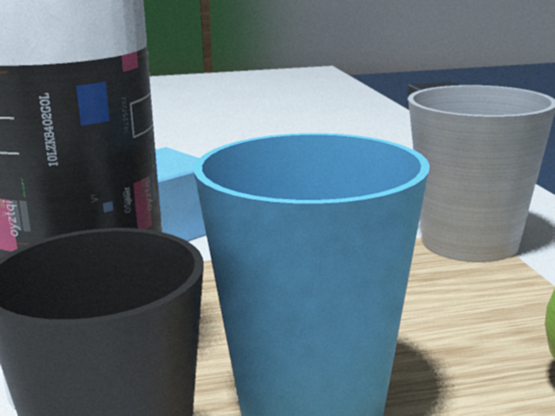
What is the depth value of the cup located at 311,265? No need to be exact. 25 cm
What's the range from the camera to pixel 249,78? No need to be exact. 103 cm
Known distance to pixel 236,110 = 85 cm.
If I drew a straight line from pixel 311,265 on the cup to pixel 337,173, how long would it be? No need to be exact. 8 cm
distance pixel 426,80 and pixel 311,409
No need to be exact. 471 cm
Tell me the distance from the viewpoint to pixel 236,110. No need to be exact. 85 cm
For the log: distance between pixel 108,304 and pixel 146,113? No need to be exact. 8 cm
